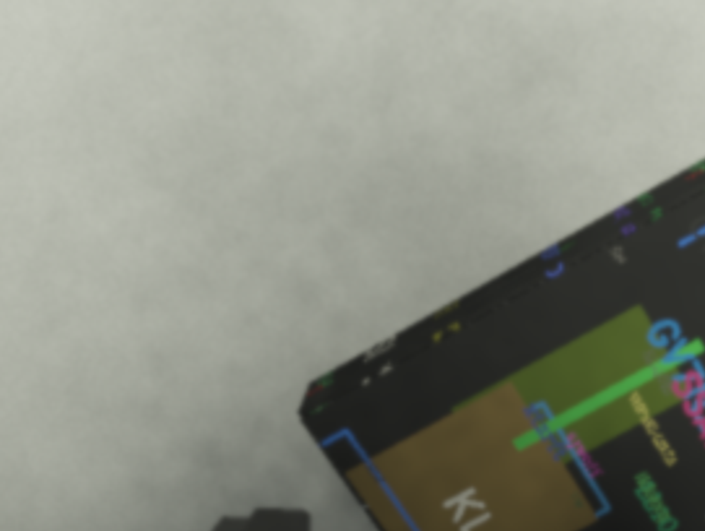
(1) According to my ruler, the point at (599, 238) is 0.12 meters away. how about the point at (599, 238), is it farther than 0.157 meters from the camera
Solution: No
